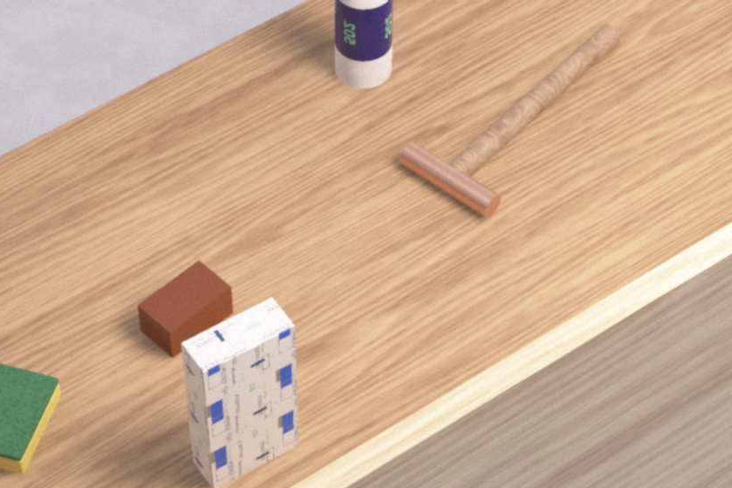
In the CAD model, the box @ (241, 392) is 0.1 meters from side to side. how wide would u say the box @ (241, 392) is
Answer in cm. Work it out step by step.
Real span: about 10.0 cm, as given
No estimate is needed, so the answer is 10.0 cm.
